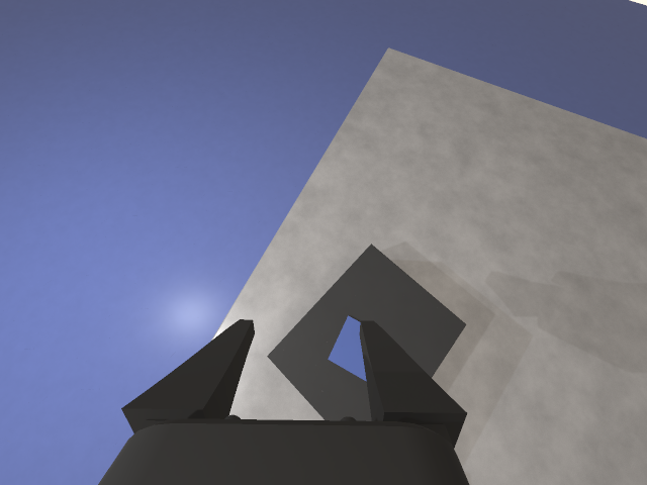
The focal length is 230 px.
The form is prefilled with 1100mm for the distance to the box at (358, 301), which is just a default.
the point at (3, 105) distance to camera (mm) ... 1624
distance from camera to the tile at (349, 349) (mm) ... 286
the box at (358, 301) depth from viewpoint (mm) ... 310
